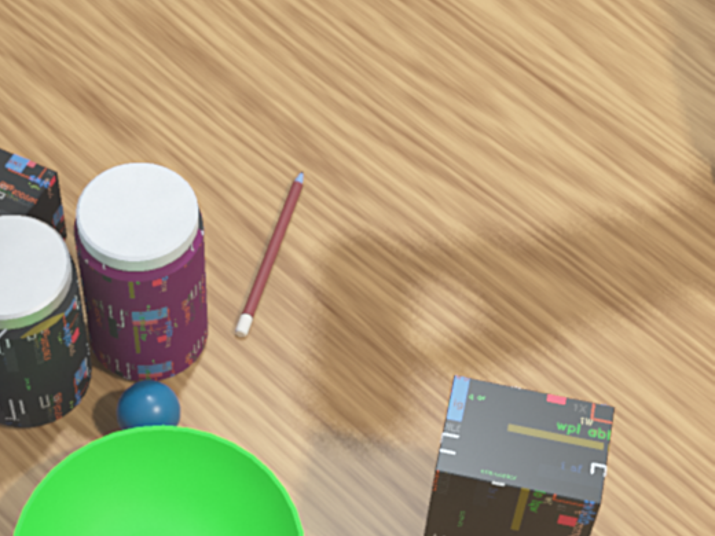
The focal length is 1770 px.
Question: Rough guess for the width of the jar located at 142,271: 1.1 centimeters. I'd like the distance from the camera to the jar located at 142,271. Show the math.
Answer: Actual size: about 8.0 cm
Edges: (80, 274), (205, 269)
Size in pixels = sqrt((205 - 80)^2 + (274 - 269)^2) = 125 px
Depth = focal length * actual size / size in pixels = 1770 * 8.0 / 125 = 113.3 cm
